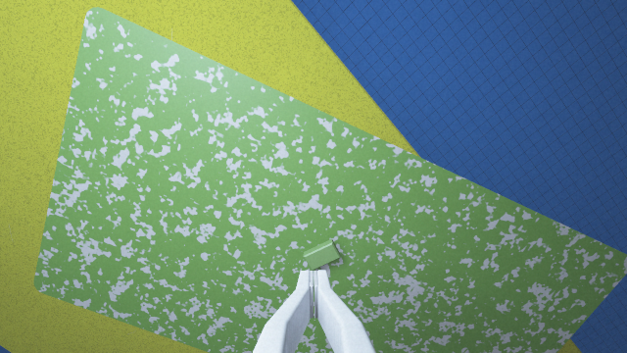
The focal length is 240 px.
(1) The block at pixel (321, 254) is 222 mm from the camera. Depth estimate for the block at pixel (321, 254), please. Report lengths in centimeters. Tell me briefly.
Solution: The camera sees the block at pixel (321, 254) at a depth of 22.2 cm.
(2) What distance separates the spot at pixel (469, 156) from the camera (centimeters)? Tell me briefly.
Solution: Along the camera's viewing axis, the spot at pixel (469, 156) is 86.2 cm out.
